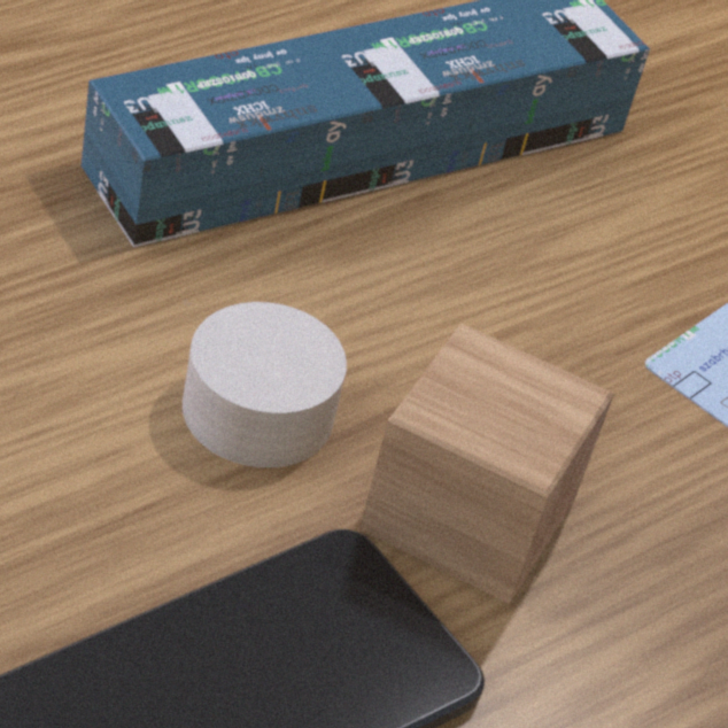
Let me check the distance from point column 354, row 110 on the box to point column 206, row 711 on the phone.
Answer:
~238 mm
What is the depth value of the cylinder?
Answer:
~621 mm
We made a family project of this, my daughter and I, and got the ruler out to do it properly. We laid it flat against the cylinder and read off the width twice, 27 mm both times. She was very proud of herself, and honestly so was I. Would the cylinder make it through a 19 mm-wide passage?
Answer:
no
